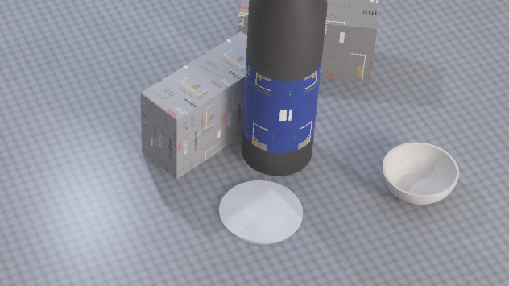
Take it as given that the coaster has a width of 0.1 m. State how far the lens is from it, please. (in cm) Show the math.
Real size = 10.0 cm, as given
Edges: (219, 212), (302, 212)
Apparent size = 302 - 219 = 83 px
Focal length ≈ 1370 px
Depth = focal length * real size / apparent size = 1370 * 10.0 / 83 = 165.1 cm
